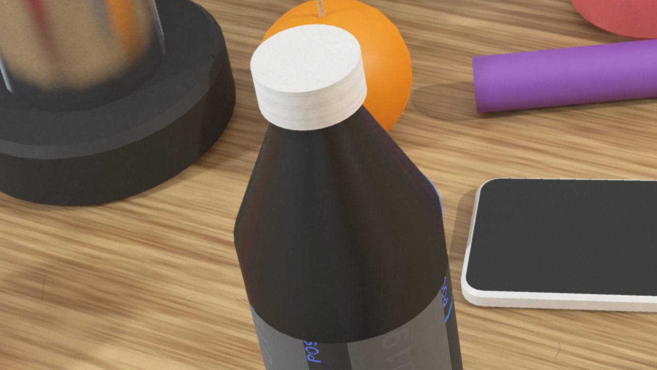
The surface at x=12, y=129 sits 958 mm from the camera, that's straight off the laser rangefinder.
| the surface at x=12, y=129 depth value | 958 mm |
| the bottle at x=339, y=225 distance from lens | 606 mm |
